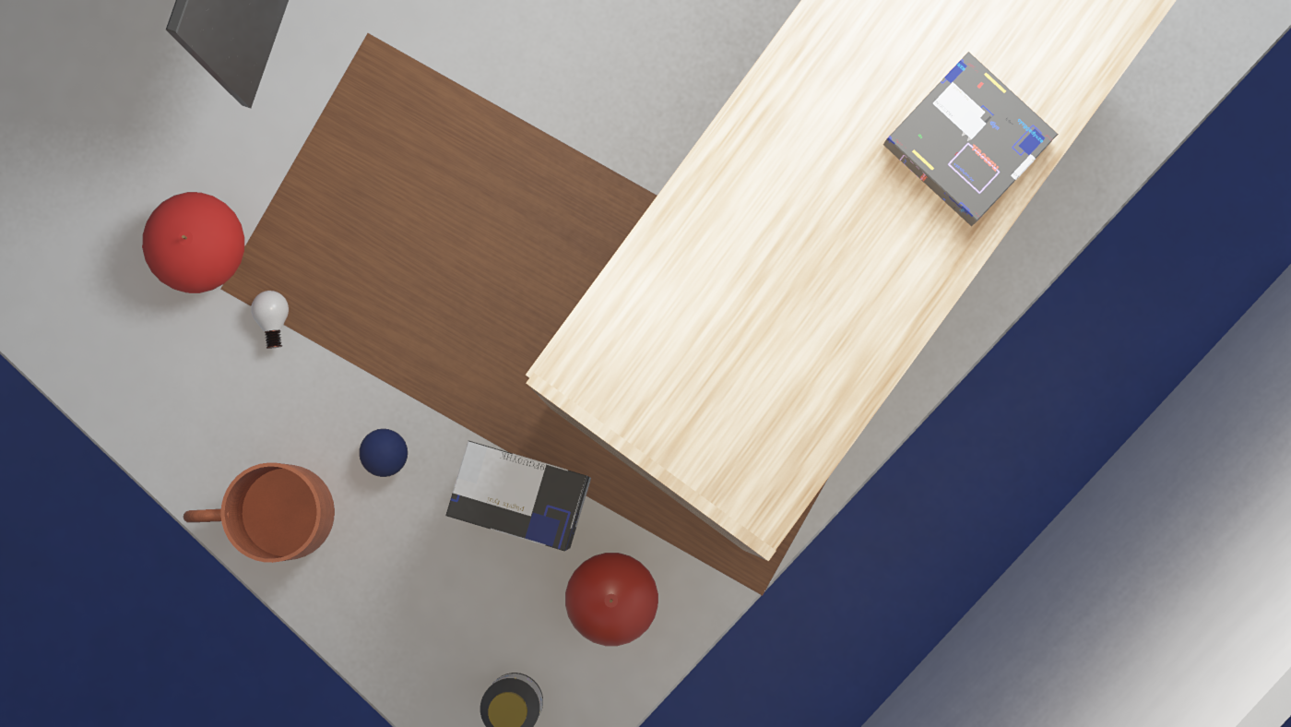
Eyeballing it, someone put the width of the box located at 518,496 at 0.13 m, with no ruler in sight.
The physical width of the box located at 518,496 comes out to 0.06 m.
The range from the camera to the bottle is 2.07 m.
